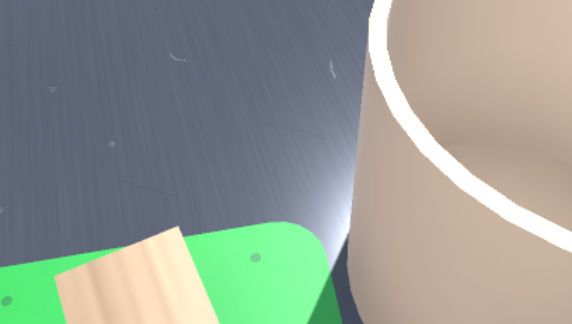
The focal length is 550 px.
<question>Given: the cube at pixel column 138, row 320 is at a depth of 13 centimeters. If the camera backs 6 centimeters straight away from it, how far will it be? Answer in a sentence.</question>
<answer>That would be 19 centimeters.</answer>
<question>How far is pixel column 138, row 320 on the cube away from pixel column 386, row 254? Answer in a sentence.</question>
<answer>I get 6 centimeters.</answer>
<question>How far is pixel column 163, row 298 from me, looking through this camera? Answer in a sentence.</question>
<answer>It's 13.3 centimeters away.</answer>
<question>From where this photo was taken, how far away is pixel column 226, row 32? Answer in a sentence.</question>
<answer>The camera is 24.5 centimeters from pixel column 226, row 32.</answer>
